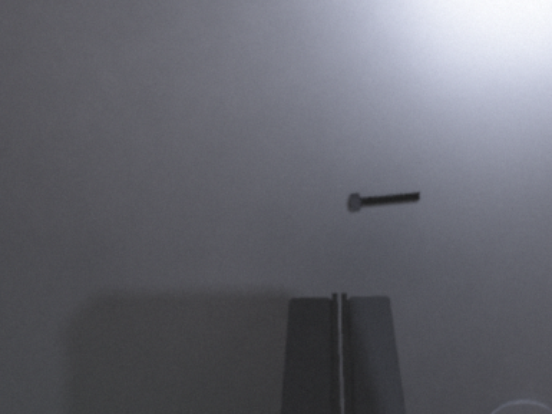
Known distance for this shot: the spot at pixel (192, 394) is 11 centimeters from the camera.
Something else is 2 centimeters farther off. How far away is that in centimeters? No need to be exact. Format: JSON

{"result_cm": 13}

